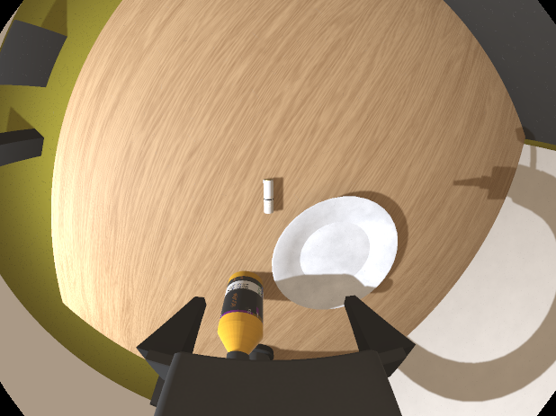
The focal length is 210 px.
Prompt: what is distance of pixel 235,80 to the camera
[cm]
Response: The camera is 25 centimeters from pixel 235,80.

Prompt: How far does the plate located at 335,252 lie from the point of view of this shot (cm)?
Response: It's 34 centimeters away.

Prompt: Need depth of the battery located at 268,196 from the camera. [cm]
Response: About 29 centimeters.

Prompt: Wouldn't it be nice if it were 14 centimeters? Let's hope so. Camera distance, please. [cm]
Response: I'd estimate 29 centimeters.

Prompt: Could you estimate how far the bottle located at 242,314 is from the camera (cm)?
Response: It's roughly 25 centimeters from the lens.

